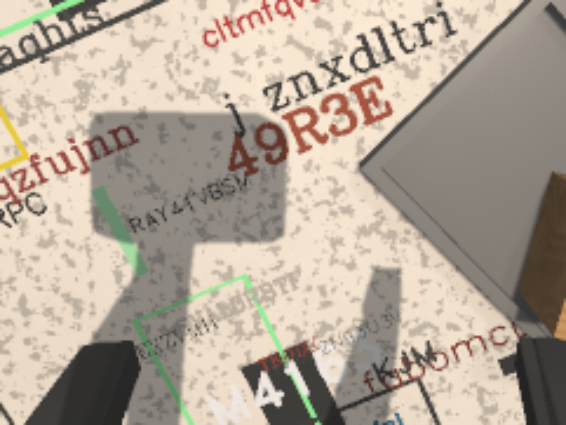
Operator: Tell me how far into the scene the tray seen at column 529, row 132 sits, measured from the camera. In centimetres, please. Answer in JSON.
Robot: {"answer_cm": 23.6}
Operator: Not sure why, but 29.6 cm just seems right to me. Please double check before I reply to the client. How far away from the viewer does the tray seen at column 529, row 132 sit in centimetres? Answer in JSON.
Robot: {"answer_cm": 23.6}
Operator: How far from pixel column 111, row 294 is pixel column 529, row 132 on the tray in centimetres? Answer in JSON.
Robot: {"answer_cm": 14.7}
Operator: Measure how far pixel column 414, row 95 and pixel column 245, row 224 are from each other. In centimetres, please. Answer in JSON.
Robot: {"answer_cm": 6.9}
